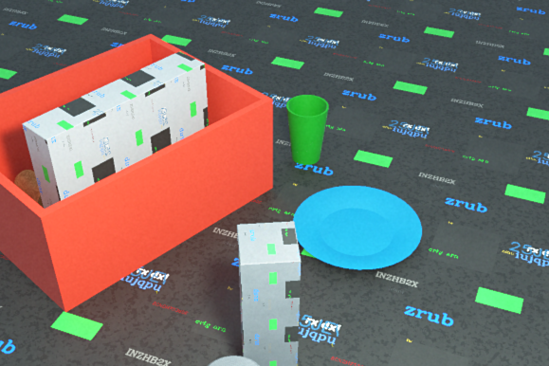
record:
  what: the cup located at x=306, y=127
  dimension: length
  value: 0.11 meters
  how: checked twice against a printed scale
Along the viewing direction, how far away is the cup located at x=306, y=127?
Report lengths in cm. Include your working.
Real size = 11.0 cm (your figure)
Edges: (307, 95), (307, 164)
Size in pixels = 164 − 95 = 69 px
Focal length ≈ 760 px
Distance from the camera = focal length × real size ÷ size in pixels = 760 × 11.0 ÷ 69 = 121.2 cm
